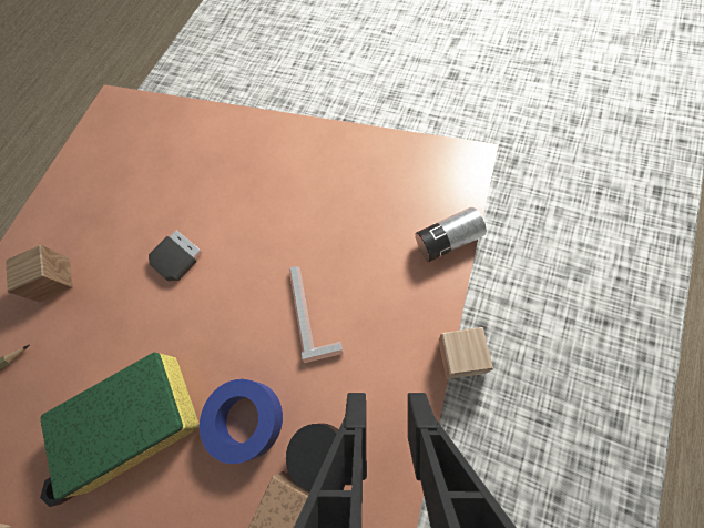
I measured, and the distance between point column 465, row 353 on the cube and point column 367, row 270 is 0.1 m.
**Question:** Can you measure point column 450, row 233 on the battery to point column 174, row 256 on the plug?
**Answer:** Straight line: 0.23 m.

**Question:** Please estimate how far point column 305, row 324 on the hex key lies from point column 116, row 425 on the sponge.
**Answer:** It comes to 0.14 m.

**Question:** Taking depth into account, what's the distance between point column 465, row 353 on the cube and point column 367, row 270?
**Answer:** It's 0.1 m.

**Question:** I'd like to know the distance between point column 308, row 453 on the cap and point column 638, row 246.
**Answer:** 0.28 m

